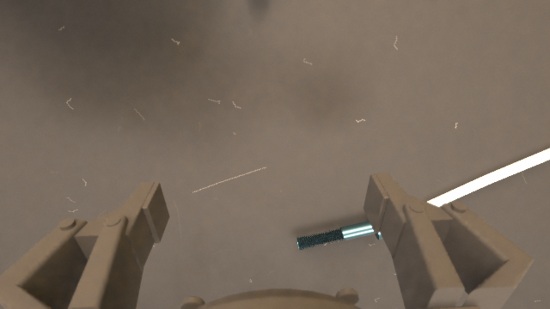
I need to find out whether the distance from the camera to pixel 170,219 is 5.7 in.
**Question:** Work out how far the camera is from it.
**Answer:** roughly 8 in

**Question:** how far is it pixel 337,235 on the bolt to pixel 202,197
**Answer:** roughly 4 in

